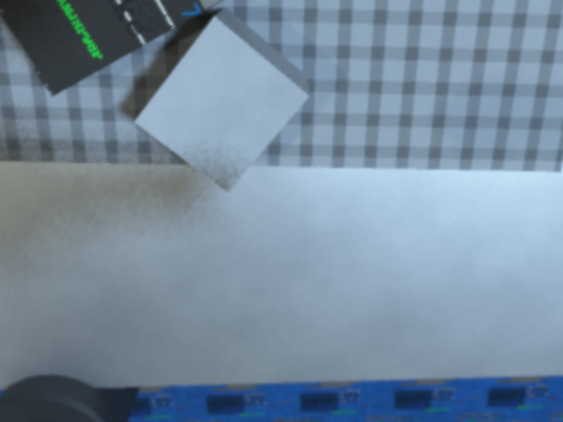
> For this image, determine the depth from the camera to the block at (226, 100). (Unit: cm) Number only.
29.7
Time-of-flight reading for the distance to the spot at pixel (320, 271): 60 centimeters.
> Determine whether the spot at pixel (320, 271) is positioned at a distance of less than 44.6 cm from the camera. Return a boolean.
false
